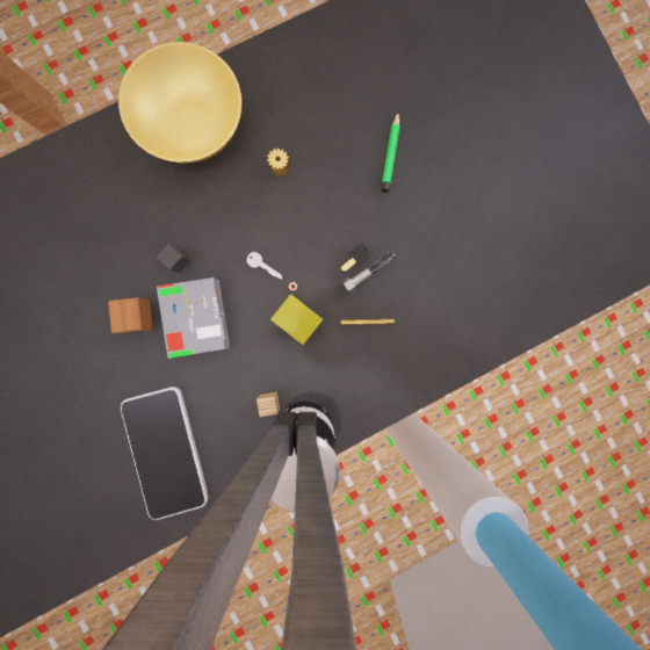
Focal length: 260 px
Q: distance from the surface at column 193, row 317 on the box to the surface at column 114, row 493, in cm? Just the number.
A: 25.4
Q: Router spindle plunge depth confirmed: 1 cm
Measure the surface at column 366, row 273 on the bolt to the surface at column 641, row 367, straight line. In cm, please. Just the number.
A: 188.6
